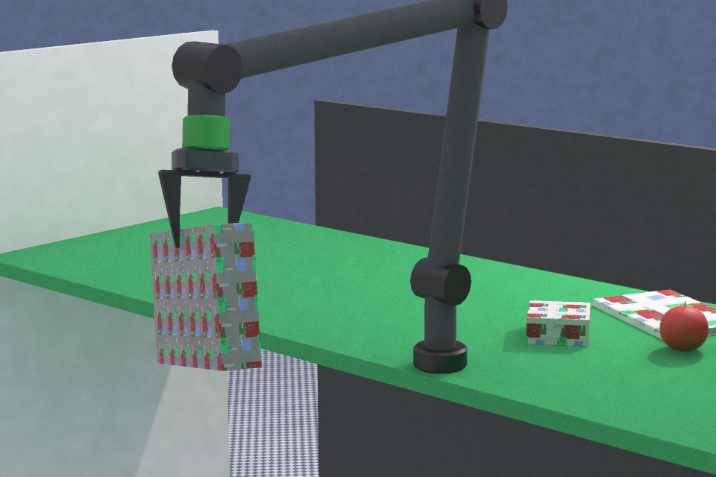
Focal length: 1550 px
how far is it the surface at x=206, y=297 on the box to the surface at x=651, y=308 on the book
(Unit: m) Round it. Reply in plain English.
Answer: The vector from the surface at x=206, y=297 on the box to the surface at x=651, y=308 on the book has a length of 1.1 m.
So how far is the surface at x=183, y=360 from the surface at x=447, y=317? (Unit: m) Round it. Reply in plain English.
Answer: In the real scene, the surface at x=183, y=360 and the surface at x=447, y=317 are separated by 0.5 m, point to point.
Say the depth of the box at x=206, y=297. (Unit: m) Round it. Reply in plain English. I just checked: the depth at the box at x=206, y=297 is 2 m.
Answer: Measured from the camera, the box at x=206, y=297 is 2 m away.
